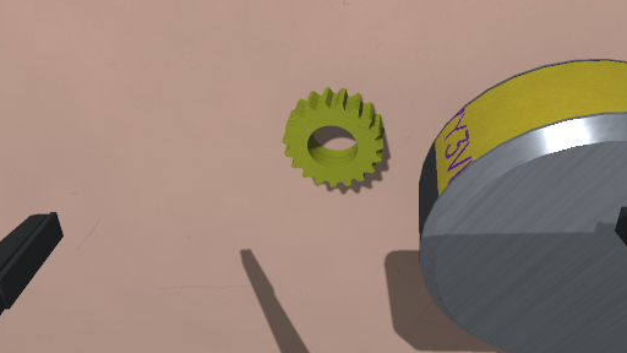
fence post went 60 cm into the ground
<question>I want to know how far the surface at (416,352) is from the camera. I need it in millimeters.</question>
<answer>218 millimetres from the camera.</answer>
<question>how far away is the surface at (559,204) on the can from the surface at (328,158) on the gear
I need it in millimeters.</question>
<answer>approx 66 millimetres</answer>
